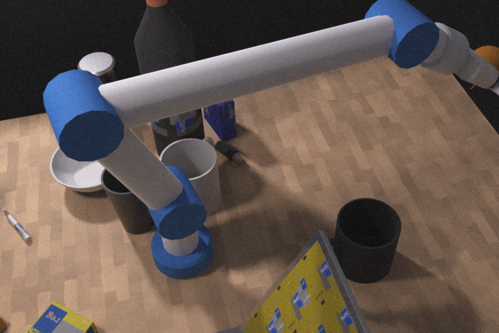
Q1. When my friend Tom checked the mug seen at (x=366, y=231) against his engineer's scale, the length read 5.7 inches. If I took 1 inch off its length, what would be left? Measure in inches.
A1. 4.7

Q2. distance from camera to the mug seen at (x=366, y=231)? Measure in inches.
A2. 41.3

